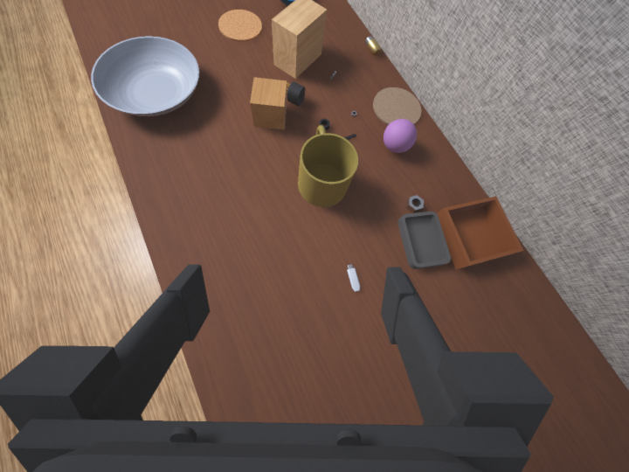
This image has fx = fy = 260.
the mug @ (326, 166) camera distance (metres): 0.48
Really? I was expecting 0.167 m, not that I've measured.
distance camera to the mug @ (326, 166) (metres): 0.48
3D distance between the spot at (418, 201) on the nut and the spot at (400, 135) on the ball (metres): 0.118
